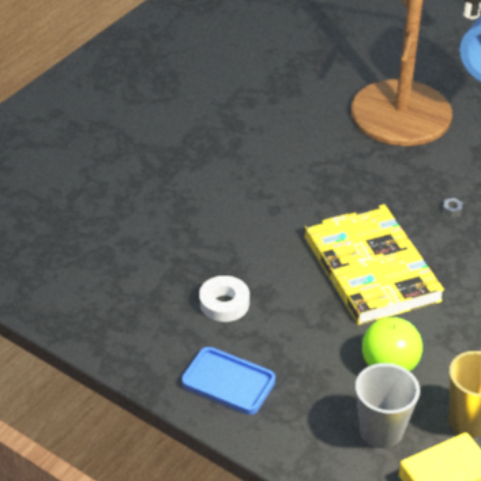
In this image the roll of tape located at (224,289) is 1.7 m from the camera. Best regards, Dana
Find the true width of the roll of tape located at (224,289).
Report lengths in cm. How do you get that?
Depth: about 170.0 cm (as stated)
Endpoints: (200, 299), (247, 299)
Span in the image = 247 - 200 = 47 px
Focal length: about 1250 px
True span = depth * span in the image / focal length = 170.0 * 47 / 1250 = 6.4 cm
